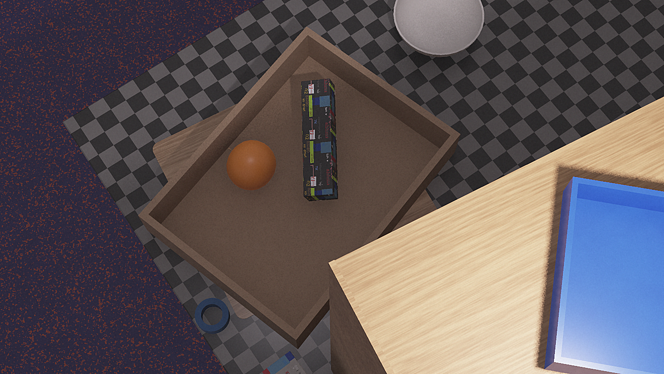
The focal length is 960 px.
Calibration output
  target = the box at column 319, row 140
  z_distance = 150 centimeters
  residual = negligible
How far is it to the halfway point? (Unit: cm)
75 centimeters.
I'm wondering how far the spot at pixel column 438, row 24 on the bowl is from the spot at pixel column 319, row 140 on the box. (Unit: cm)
Roughly 31.5 centimeters.
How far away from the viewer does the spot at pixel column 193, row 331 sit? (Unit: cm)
Roughly 222.7 centimeters.
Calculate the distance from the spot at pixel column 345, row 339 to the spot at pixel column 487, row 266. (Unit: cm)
Roughly 22.8 centimeters.
